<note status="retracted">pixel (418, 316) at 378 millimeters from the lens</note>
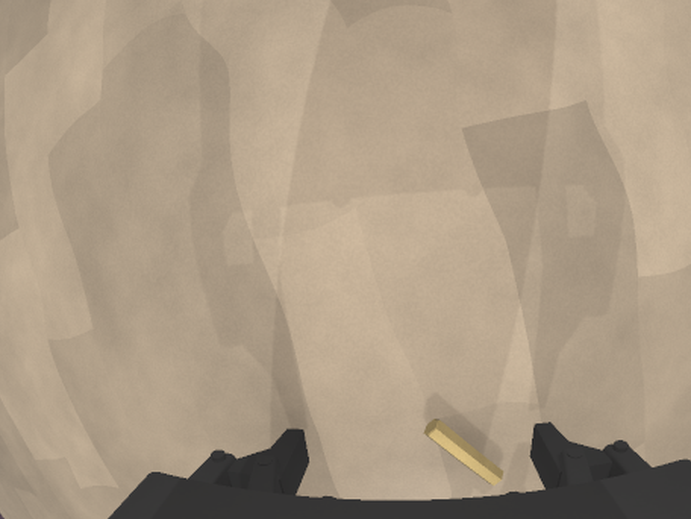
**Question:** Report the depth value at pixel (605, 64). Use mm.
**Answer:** about 89 millimeters

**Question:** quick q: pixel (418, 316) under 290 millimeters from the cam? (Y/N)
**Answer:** Y

